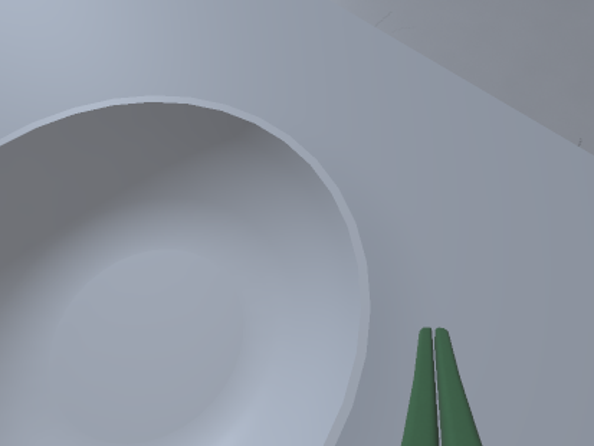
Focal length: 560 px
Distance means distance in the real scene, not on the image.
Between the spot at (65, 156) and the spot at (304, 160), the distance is 95 mm.
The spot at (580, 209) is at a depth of 214 mm.
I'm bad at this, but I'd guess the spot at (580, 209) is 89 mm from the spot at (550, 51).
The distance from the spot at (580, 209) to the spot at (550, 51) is 85 mm.
